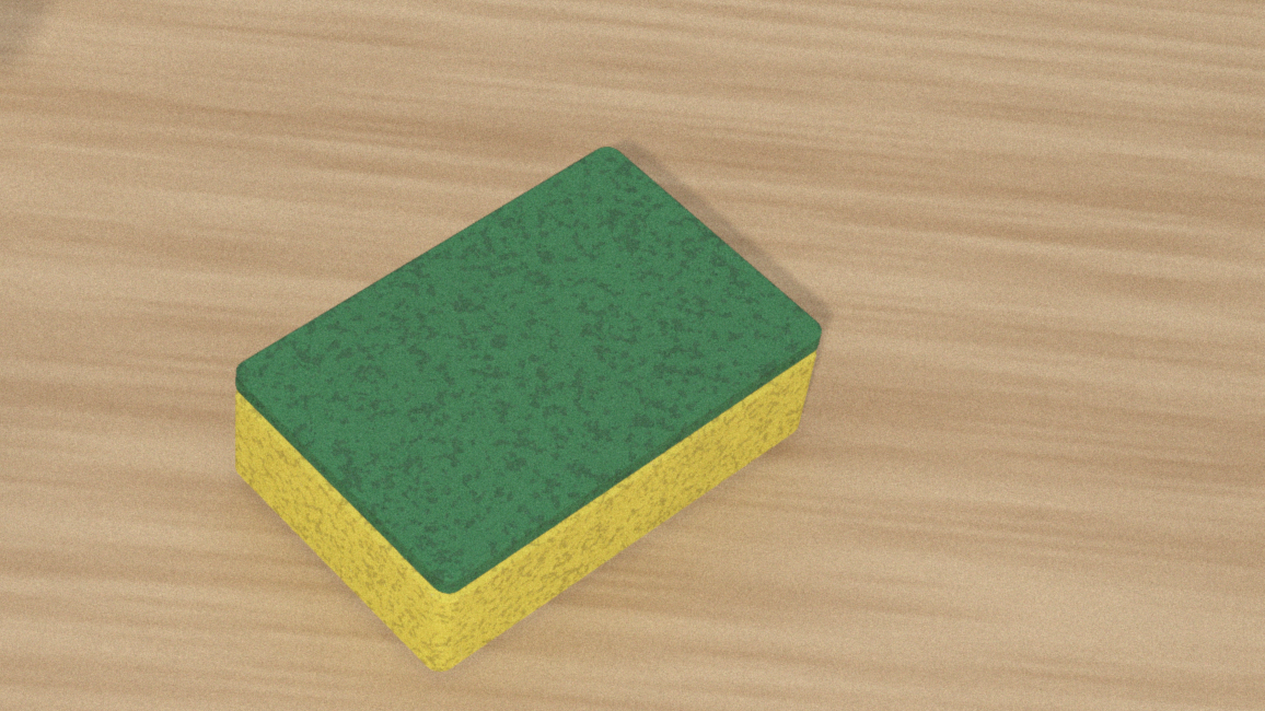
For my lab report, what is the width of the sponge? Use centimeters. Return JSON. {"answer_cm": 7.1}
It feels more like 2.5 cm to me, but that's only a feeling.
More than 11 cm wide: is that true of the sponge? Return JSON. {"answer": false}
